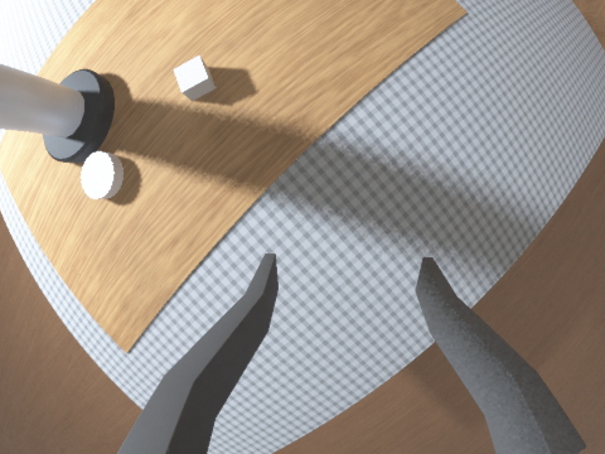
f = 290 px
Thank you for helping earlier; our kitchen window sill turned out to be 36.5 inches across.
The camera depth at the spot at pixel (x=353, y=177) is 8.8 inches.
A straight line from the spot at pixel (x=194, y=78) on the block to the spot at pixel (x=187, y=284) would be 6.6 inches long.
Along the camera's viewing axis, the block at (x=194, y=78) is 7.5 inches out.
